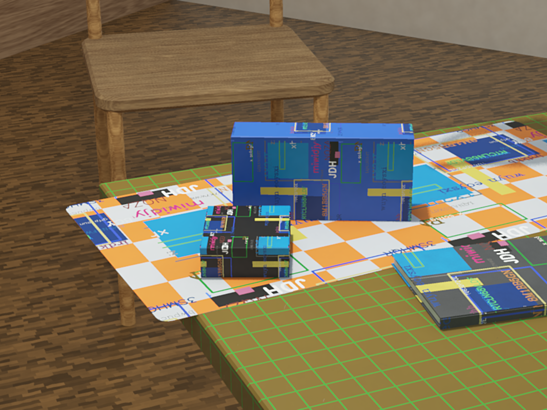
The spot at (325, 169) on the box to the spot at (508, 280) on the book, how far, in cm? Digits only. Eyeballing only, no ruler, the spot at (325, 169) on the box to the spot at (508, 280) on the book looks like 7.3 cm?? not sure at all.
21.2
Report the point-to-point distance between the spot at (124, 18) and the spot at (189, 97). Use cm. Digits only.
232.3
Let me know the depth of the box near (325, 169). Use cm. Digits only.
112.7
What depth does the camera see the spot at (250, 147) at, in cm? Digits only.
112.3
